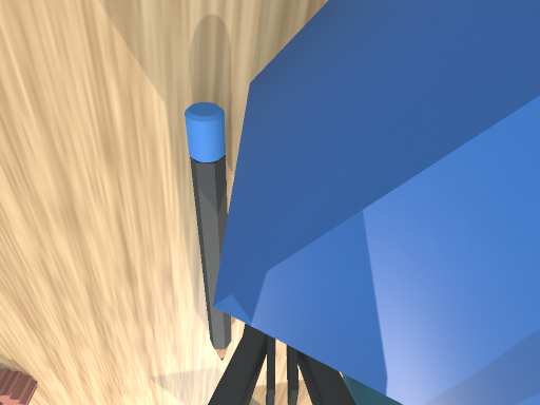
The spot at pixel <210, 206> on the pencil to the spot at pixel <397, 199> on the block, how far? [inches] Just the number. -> 3.3
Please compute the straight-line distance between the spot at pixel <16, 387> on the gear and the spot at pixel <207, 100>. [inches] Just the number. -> 8.7
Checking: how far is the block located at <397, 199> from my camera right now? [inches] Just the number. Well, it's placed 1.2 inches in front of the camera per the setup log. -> 1.2
